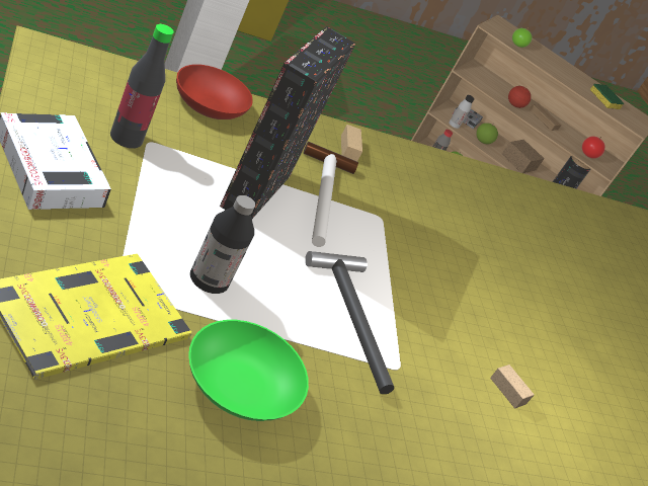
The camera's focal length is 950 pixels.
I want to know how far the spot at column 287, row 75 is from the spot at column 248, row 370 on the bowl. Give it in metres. 0.46
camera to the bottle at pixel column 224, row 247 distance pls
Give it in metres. 1.43
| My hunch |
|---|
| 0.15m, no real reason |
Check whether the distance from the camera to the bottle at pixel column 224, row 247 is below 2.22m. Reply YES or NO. YES
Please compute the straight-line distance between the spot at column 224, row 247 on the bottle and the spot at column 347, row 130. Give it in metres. 0.63
